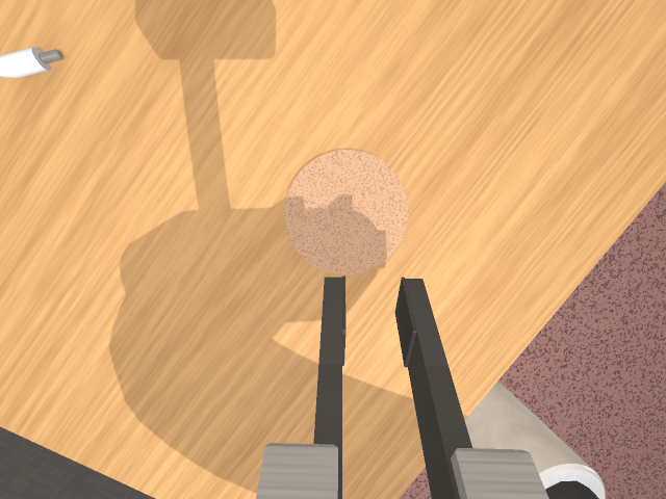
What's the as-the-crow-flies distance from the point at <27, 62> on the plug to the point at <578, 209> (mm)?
380
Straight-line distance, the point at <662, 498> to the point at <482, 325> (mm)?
1819
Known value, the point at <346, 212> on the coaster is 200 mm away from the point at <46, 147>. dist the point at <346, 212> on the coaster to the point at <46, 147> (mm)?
200
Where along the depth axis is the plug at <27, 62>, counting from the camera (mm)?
185
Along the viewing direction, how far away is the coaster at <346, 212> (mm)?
230
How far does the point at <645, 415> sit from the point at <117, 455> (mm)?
1731
